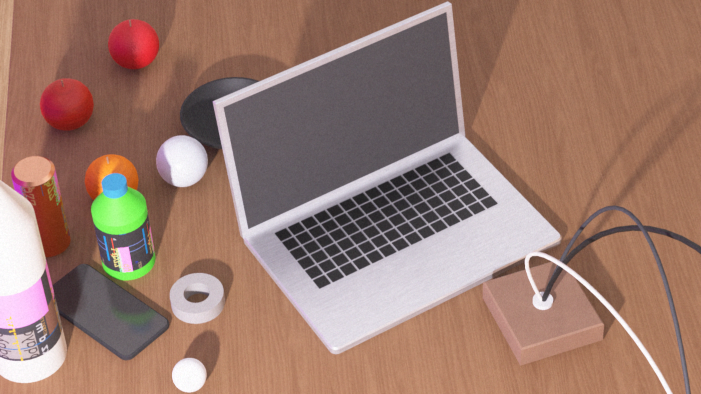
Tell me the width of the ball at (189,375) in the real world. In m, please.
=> 0.04
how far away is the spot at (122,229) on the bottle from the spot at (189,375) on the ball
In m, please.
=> 0.21
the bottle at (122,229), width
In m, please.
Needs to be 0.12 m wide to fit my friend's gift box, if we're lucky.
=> 0.07
